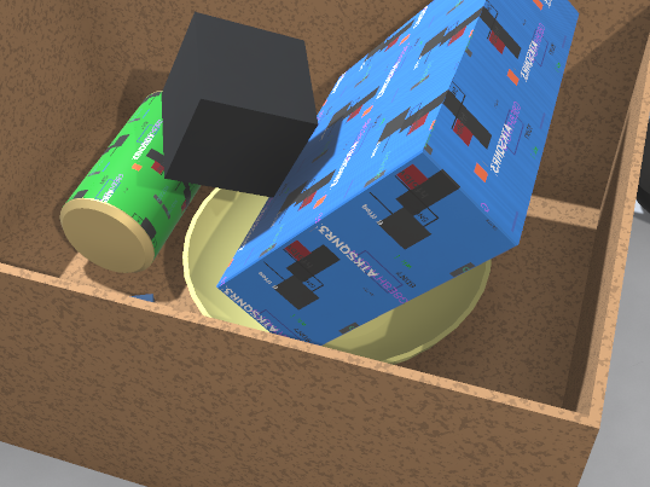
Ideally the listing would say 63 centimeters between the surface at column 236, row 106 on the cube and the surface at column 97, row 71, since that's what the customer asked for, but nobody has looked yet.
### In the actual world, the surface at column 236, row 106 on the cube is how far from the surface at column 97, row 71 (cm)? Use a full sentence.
The straight-line distance between the surface at column 236, row 106 on the cube and the surface at column 97, row 71 is 30 centimeters.

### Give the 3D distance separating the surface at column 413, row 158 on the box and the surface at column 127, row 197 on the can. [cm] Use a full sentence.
The vector from the surface at column 413, row 158 on the box to the surface at column 127, row 197 on the can has a length of 25.6 centimeters.

